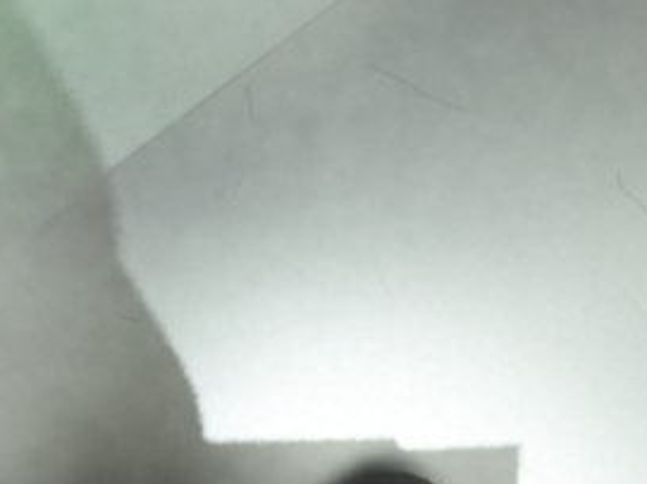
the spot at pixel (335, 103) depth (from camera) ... 14.1 centimetres
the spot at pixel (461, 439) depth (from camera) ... 15.1 centimetres
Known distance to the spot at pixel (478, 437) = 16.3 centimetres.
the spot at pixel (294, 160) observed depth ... 15.1 centimetres
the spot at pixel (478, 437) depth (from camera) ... 16.3 centimetres
